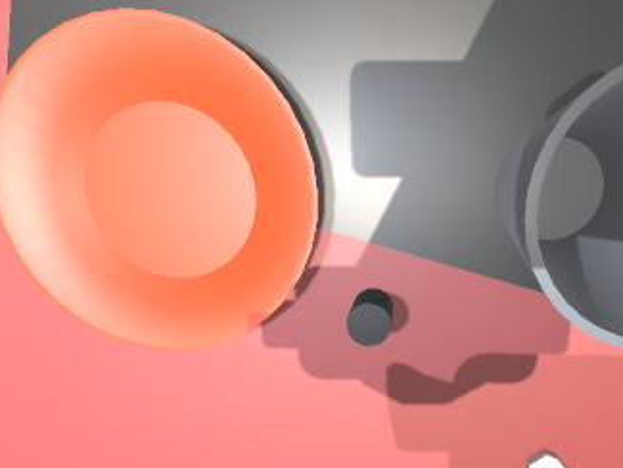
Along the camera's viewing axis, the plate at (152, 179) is 25 centimetres out.
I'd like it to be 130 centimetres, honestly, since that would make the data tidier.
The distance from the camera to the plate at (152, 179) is 25 centimetres.
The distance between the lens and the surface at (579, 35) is 20 centimetres.
